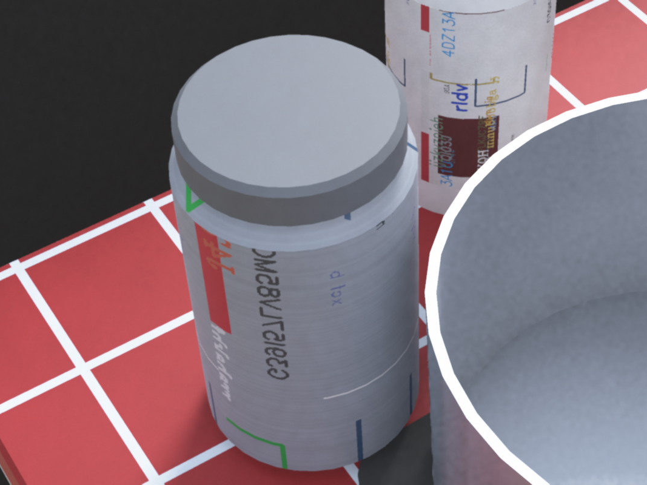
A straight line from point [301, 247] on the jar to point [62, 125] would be 35.3 cm long.
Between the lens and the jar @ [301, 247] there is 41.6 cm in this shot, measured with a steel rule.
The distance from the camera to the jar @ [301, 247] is 41.6 cm.
